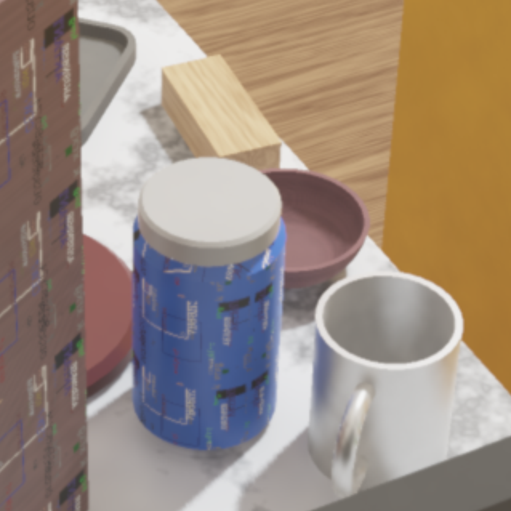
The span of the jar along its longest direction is 0.14 m.
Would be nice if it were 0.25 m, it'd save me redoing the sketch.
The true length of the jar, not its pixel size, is 0.14 m.
